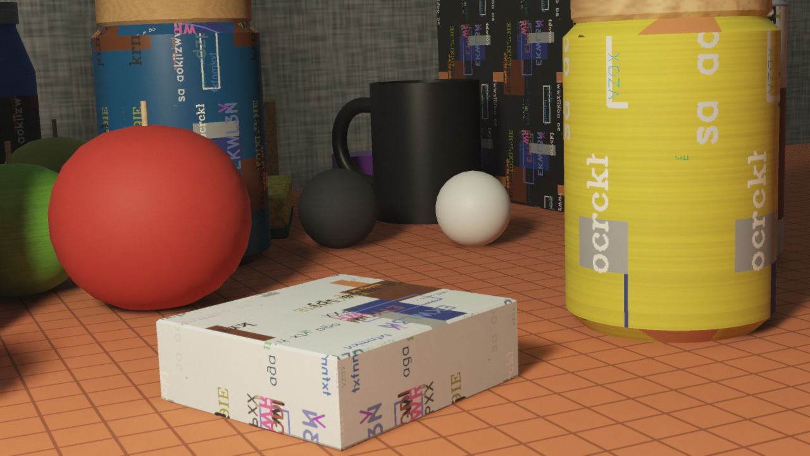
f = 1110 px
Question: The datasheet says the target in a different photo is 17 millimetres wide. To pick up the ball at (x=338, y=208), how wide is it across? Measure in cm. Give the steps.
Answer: Distance ≈ 58.2 cm
Edge pixels: (298, 208), (378, 208)
Span in pixels = 378 - 298 = 80 px
Physical span = distance * span in pixels / focal length = 58.2 * 80 / 1110 = 4.2 cm
